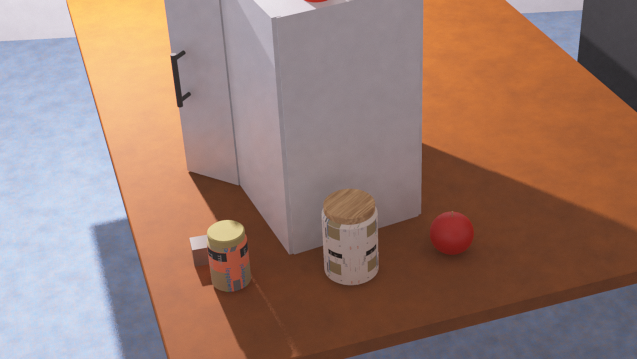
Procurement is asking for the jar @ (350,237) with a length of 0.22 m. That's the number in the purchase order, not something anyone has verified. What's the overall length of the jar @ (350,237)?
approximately 0.16 m
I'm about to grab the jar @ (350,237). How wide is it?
approximately 0.09 m
